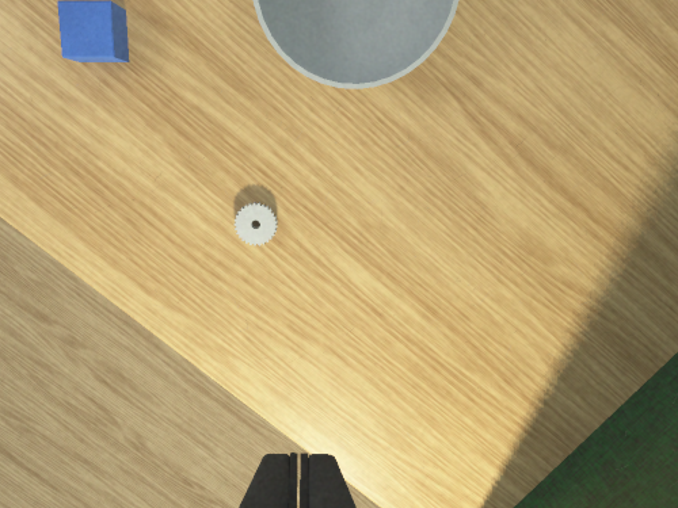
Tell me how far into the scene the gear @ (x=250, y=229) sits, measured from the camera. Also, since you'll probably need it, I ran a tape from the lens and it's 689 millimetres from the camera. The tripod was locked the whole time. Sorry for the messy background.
It's 689 millimetres, as stated.

